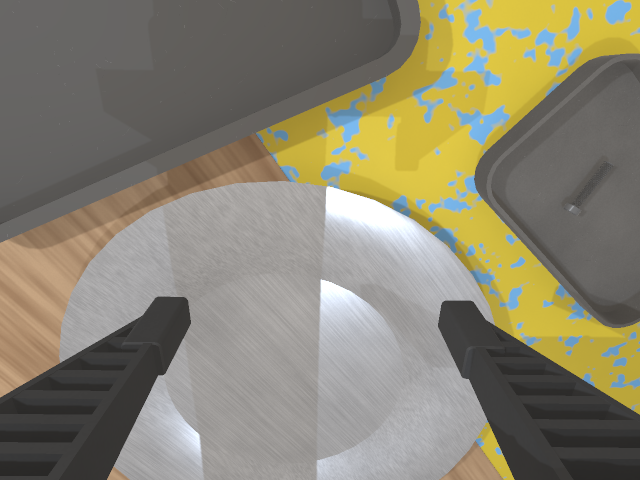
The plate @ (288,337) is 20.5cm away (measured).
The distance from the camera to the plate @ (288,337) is 20.5cm.
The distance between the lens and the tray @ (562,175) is 17.5cm.
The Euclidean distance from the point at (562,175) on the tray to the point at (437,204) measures 5.6cm.
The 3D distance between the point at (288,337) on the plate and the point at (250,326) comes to 2.1cm.
